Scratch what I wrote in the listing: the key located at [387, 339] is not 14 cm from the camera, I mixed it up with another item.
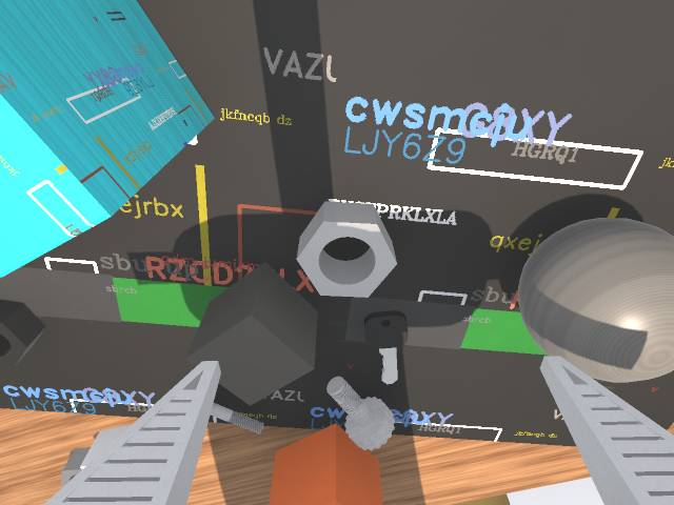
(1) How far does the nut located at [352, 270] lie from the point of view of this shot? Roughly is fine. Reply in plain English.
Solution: The nut located at [352, 270] has a depth from the camera of 16 cm.
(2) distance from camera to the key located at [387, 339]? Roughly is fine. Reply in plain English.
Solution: The key located at [387, 339] has a depth from the camera of 19 cm.
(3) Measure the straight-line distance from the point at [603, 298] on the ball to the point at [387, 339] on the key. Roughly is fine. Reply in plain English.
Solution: Measured point to point, the point at [603, 298] on the ball and the point at [387, 339] on the key are 9 cm apart.
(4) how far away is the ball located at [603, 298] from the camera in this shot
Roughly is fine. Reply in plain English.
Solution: Relative to the camera, the ball located at [603, 298] sits at a depth of 12 cm.
